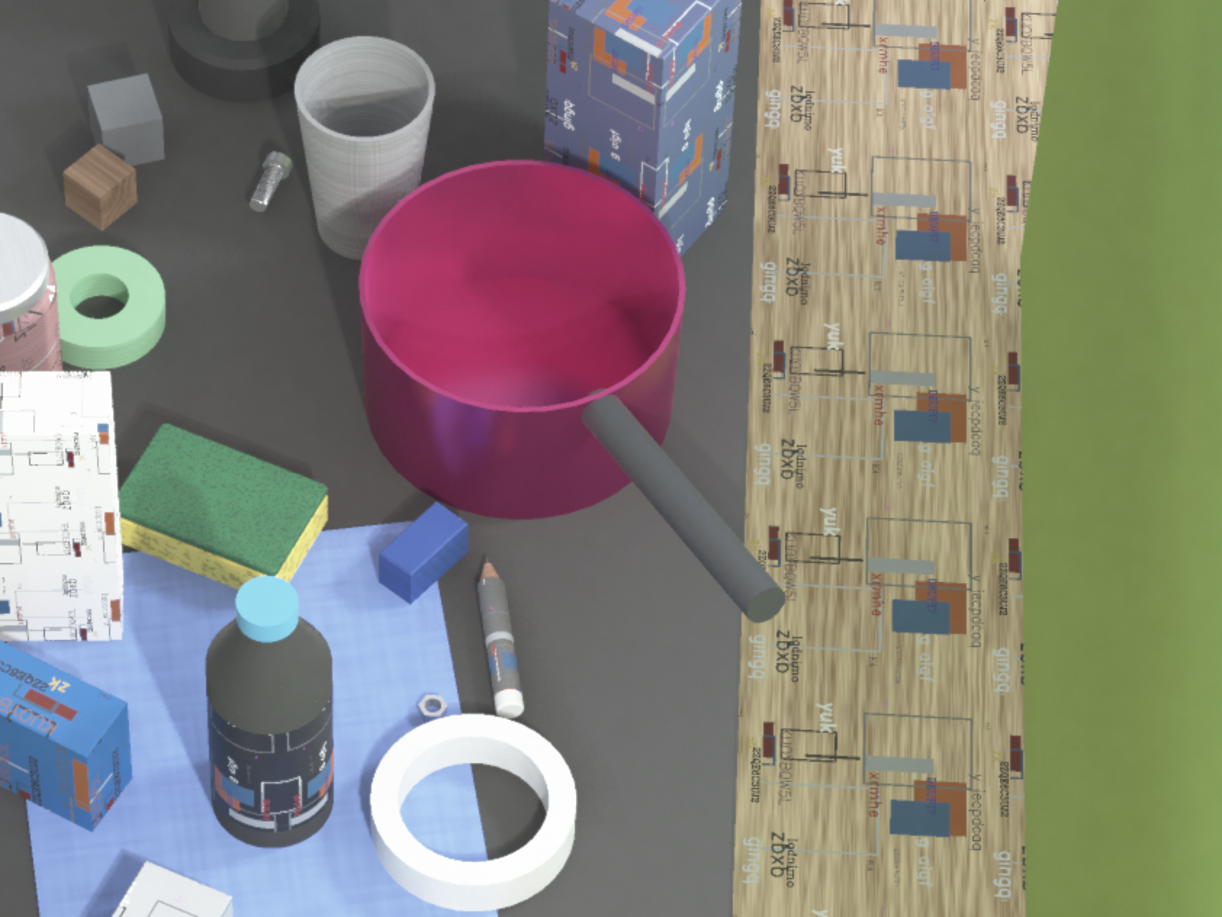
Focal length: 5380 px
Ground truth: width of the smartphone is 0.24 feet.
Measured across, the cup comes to 0.2 feet.
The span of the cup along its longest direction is 0.3 feet.
